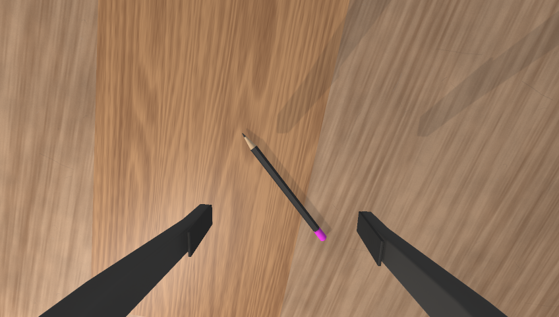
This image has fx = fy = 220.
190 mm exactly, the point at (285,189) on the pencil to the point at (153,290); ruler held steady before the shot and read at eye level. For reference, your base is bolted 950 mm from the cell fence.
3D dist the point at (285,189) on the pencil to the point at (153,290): 190 mm.
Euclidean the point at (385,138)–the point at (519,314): 257 mm.
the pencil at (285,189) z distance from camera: 216 mm.
